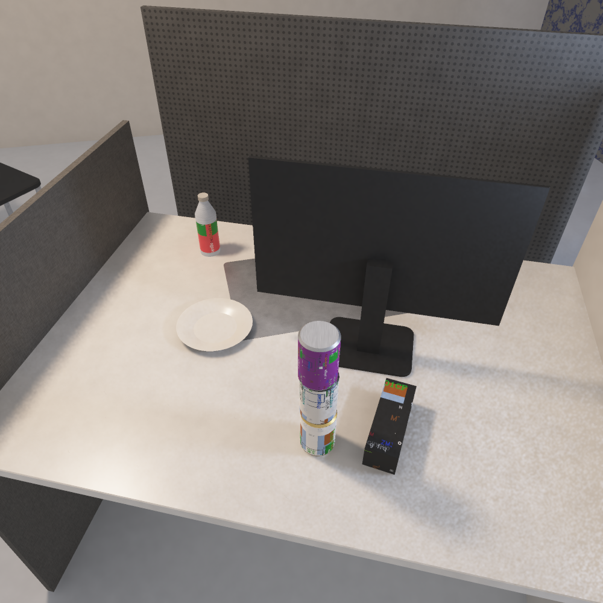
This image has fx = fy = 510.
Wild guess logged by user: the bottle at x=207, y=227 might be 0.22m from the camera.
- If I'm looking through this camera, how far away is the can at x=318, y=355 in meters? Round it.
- 0.86m.
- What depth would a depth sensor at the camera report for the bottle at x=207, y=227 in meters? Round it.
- 1.51m.
